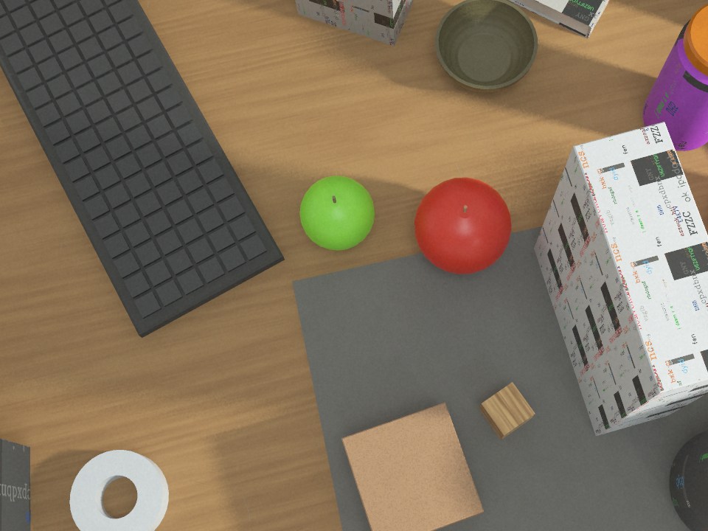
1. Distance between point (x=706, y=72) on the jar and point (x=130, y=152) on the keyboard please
Looks like 46.1 cm.
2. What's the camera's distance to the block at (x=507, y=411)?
I'd estimate 76.3 cm.
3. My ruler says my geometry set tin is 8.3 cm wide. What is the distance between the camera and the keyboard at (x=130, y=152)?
The camera is 85.7 cm from the keyboard at (x=130, y=152).
